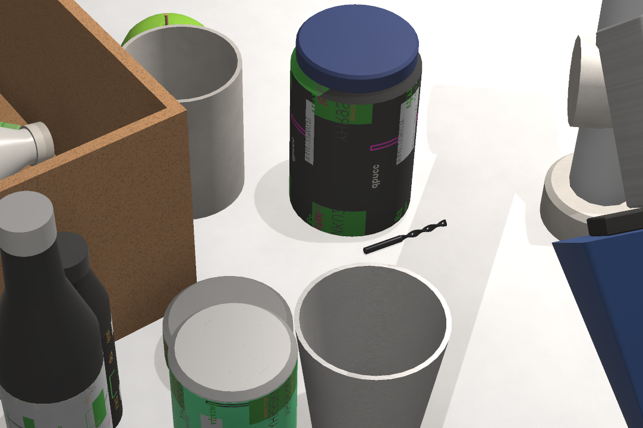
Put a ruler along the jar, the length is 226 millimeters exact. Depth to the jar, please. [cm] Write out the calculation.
Physical size: about 22.6 cm (your figure)
Opposite edges: (354, 236), (356, 4)
Apparent size = sqrt((356 - 354)^2 + (236 - 4)^2) = 232 px
Focal length: about 1410 px
Depth = focal length * physical size / apparent size = 1410 * 22.6 / 232 = 137.4 cm
